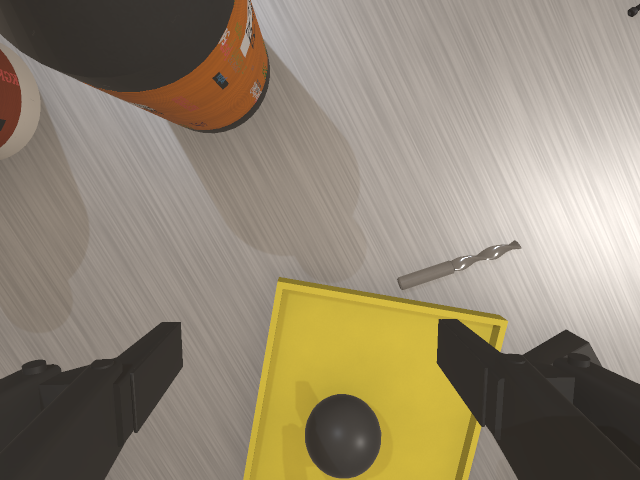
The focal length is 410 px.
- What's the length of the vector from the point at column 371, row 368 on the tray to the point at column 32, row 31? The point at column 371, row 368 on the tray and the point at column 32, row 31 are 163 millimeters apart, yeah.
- It's 163 millimeters, as stated.
